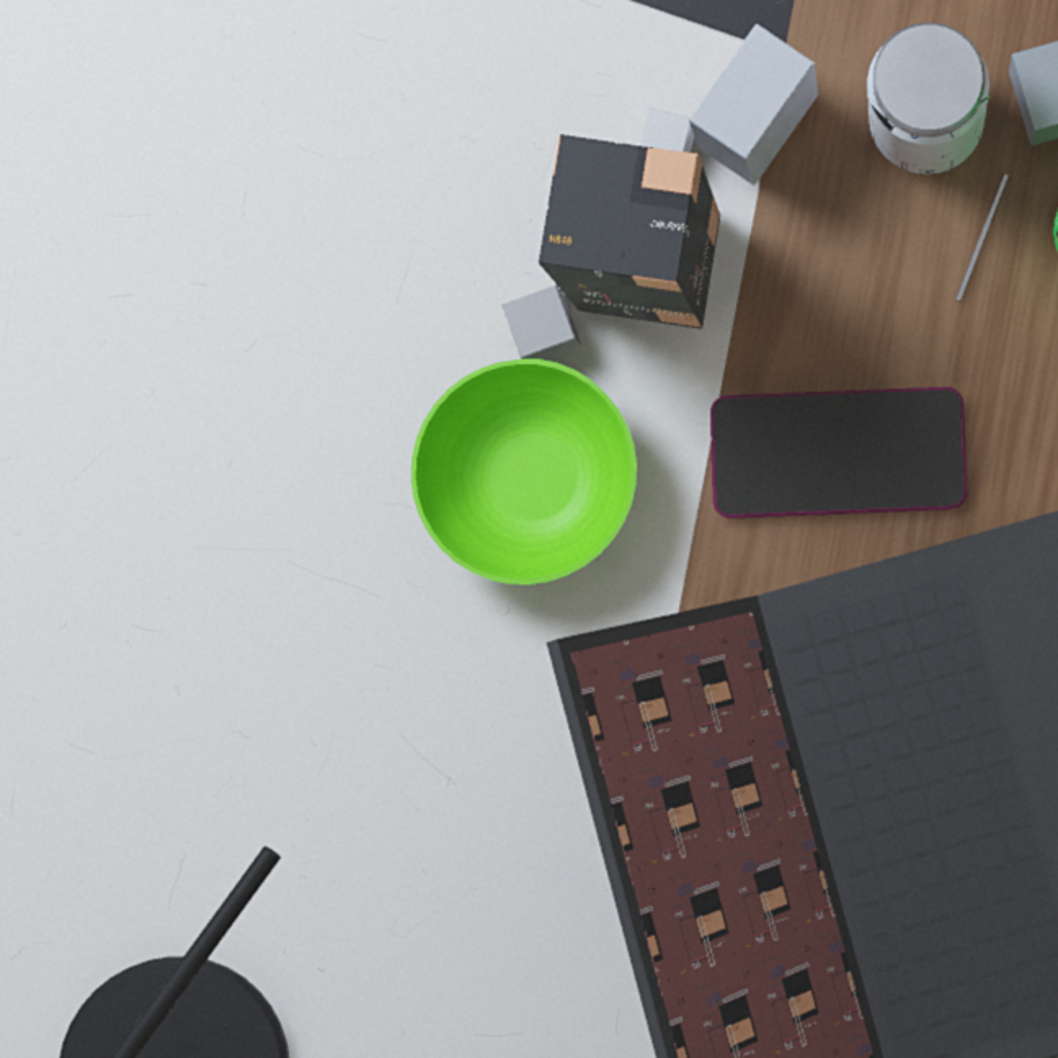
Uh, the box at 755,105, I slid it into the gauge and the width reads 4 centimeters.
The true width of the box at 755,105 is 4 centimeters.
